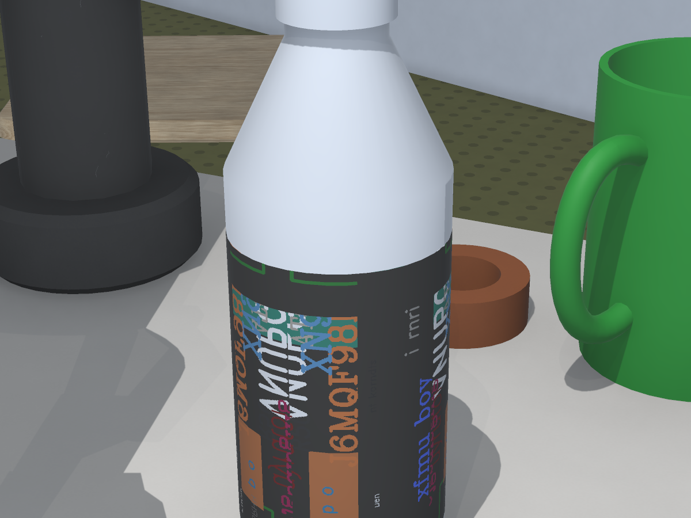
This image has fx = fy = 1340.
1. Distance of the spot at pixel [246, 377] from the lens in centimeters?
35.2 cm from the camera.
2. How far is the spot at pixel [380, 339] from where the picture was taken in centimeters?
The spot at pixel [380, 339] sits about 33.5 cm away.
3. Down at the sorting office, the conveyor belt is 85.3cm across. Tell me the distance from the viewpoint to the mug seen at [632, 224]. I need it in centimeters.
I'd say 45.5 cm.
